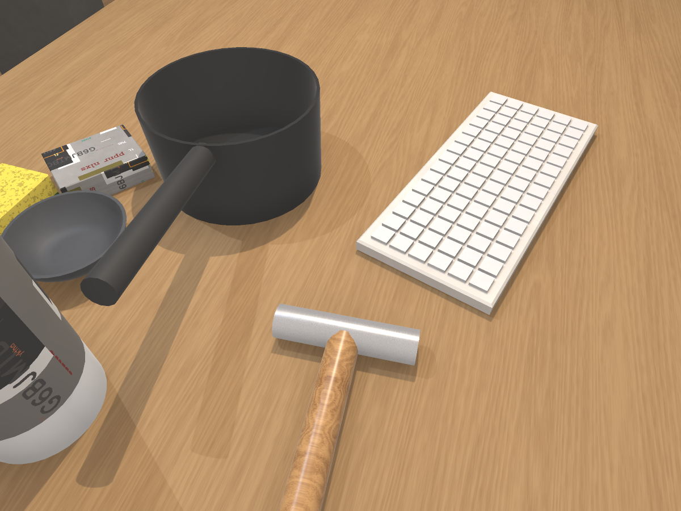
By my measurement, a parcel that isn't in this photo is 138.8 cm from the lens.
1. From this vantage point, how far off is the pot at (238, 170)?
42.1 cm
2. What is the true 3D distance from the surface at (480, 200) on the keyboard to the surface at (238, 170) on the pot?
22.8 cm
